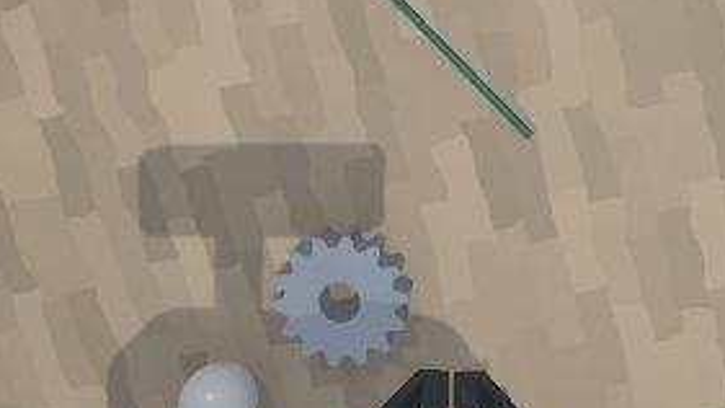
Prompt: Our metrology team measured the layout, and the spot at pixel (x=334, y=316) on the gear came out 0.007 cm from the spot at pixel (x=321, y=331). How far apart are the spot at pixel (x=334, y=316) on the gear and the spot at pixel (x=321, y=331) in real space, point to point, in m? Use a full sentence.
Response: About 0.007 metres, going by the photo. Is 0.007 cm a typo?

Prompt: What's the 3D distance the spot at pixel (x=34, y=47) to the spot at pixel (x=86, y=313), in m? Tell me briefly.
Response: 0.101 metres

